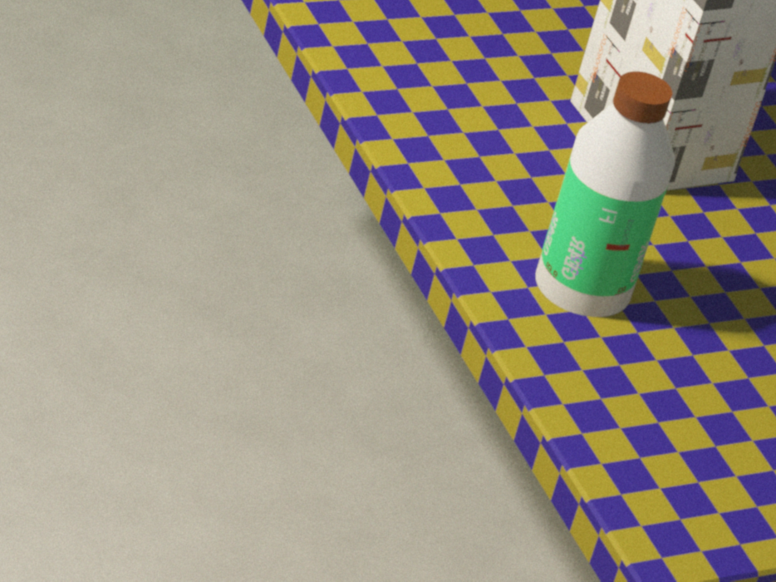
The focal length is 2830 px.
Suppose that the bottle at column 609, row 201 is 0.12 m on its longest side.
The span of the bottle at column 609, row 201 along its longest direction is 0.12 m.
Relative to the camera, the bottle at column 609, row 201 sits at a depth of 1.27 m.
